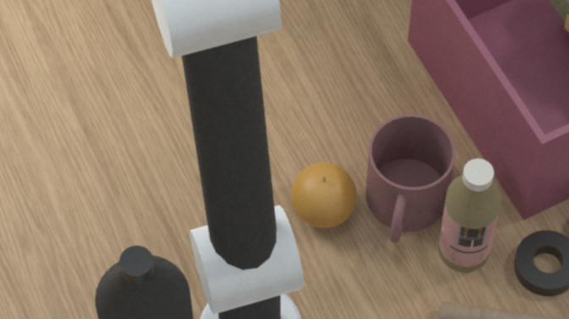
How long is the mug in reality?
0.13 m
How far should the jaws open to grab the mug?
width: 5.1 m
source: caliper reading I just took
Roughly 0.09 m. The 5.1 m figure must have the wrong number or unit.
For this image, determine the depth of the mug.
1.97 m
